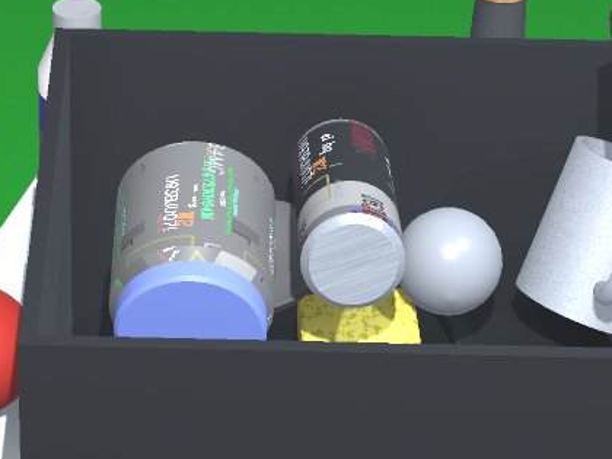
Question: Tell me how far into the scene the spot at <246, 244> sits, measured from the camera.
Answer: 1.34 m

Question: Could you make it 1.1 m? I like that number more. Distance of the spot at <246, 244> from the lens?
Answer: 1.34 m

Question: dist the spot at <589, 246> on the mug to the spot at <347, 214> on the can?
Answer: 0.14 m

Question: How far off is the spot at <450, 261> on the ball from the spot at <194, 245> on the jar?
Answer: 0.15 m

